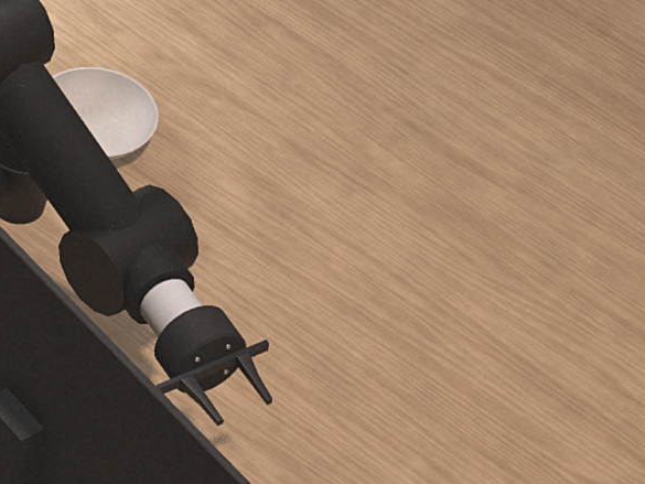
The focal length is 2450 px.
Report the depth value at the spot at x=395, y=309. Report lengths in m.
It's roughly 2.7m from the lens.

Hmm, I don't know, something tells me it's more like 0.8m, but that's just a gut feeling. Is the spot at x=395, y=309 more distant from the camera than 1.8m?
yes

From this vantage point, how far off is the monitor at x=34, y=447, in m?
I'd say 2.1m.

